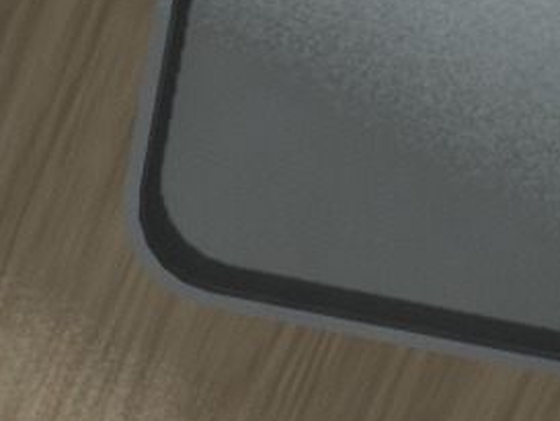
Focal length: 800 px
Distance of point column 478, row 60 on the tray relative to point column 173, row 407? 17.9 cm
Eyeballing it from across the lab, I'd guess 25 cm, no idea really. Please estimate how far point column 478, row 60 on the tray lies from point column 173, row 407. 17.9 cm
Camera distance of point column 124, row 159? 30.4 cm
